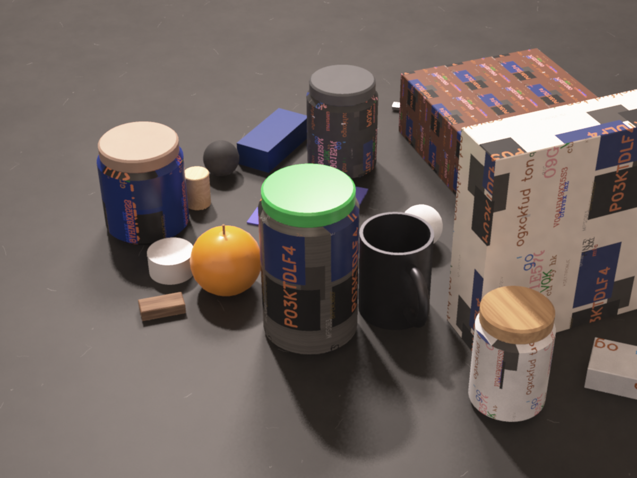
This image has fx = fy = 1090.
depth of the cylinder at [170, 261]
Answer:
1044 millimeters
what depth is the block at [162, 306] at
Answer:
1007 millimeters
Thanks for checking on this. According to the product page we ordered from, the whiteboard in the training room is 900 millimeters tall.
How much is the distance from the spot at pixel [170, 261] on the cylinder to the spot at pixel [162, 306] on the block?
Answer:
55 millimeters
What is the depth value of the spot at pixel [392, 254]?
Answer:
946 millimeters
